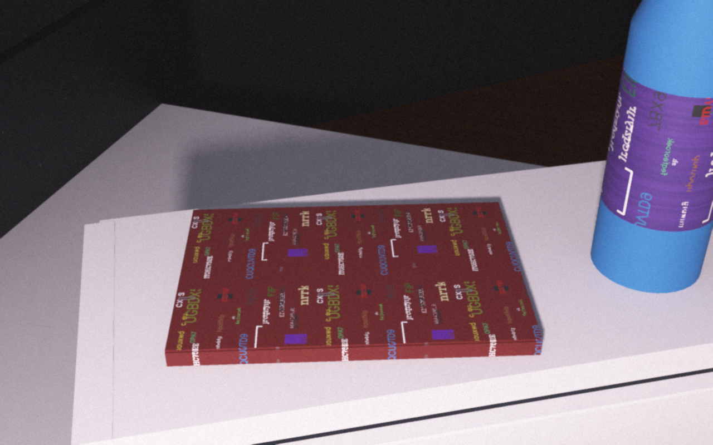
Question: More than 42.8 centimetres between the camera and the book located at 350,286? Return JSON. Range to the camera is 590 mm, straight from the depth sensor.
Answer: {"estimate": true}

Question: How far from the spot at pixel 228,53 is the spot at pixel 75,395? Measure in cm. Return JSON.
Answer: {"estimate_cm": 263.1}

